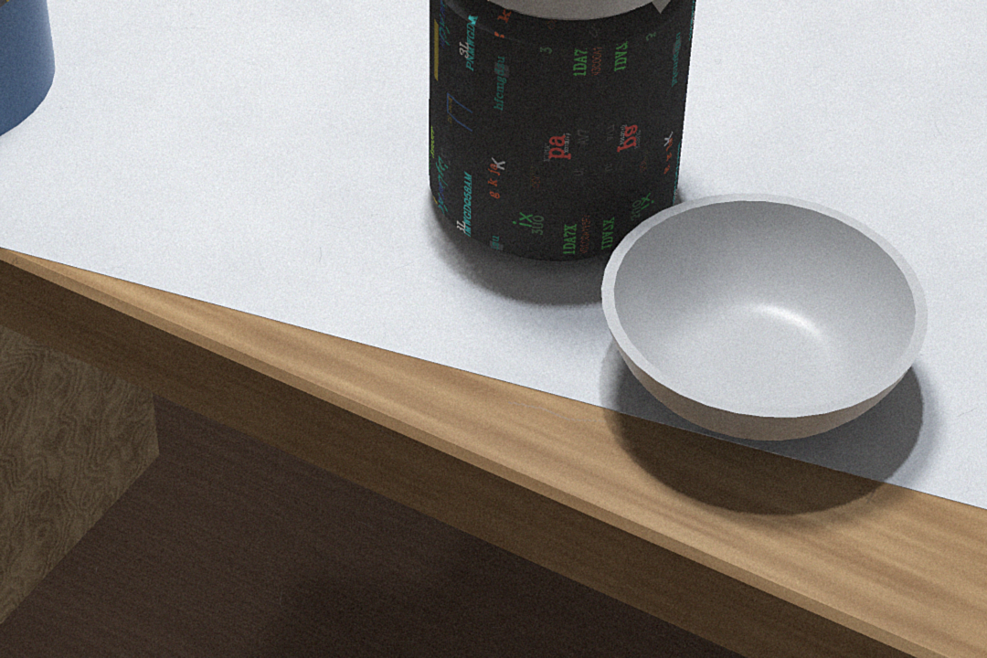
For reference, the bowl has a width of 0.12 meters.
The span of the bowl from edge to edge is 0.12 meters.
